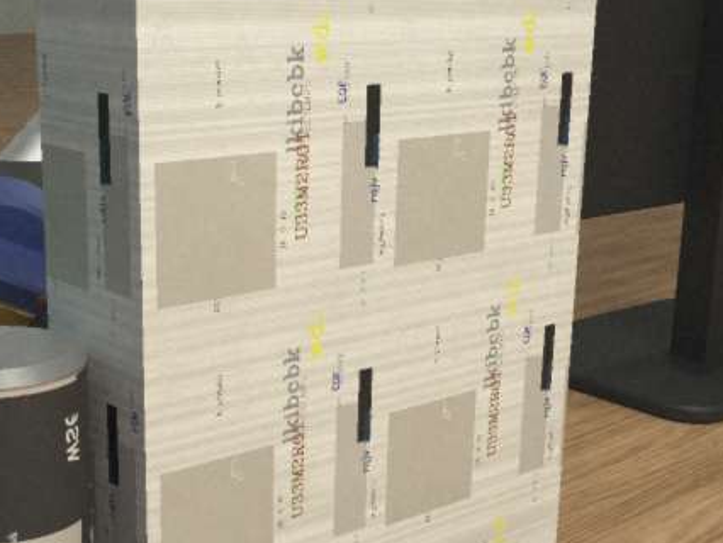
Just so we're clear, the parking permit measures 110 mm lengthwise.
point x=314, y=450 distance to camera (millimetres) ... 407
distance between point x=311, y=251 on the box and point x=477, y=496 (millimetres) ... 126
